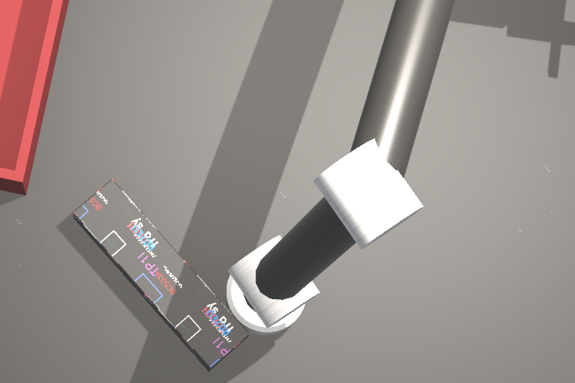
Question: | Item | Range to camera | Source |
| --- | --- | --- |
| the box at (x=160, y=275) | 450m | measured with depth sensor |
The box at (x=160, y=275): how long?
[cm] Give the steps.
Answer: 450m can't be right, so I'll go by the picture.
Distance from the camera ≈ 179.8 cm
Edge pixels: (91, 196), (229, 353)
Size in the image = sqrt((229 - 91)^2 + (353 - 196)^2) = 209 px
Focal length ≈ 2040 px
Real size = distance from the camera * size in the image / focal length = 179.8 * 209 / 2040 = 18.4 cm
